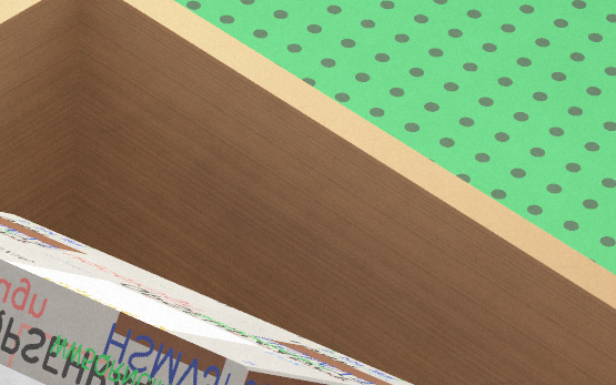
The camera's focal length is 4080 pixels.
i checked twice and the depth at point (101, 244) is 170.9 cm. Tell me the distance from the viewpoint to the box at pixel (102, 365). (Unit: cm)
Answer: 137.8
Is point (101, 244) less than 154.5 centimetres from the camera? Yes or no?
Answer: No
